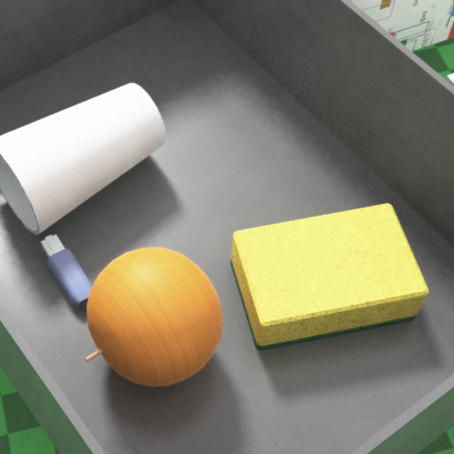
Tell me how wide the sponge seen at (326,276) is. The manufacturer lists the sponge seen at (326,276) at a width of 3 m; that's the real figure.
Roughly 3 inches. The 3 m figure must have the wrong number or unit.
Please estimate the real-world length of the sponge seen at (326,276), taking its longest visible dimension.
4.4 inches
